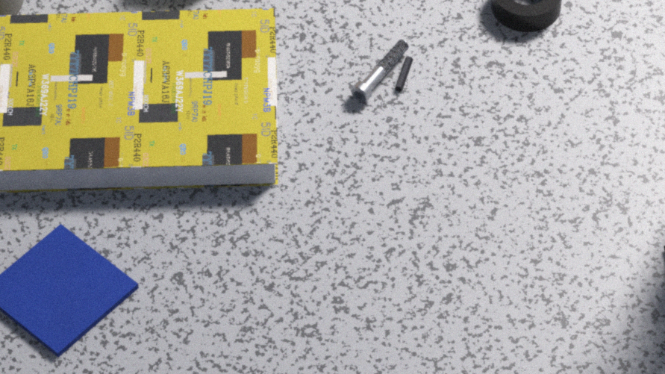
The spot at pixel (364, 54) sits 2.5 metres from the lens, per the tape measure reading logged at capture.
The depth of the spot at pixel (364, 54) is 2.5 metres.
